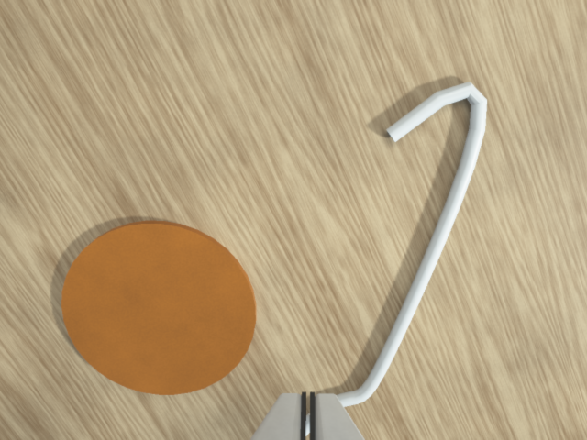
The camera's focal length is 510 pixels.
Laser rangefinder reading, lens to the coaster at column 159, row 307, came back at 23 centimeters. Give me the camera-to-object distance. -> 23 centimeters
